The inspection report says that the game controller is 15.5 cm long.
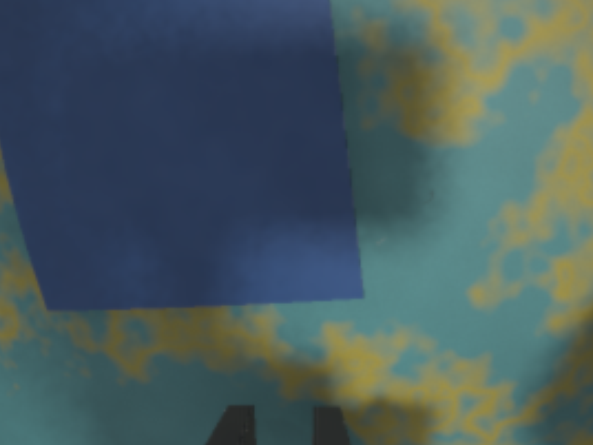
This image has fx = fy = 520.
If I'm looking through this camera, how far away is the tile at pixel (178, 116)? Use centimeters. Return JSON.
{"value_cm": 11.1}
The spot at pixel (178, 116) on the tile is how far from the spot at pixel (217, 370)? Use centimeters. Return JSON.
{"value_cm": 6.8}
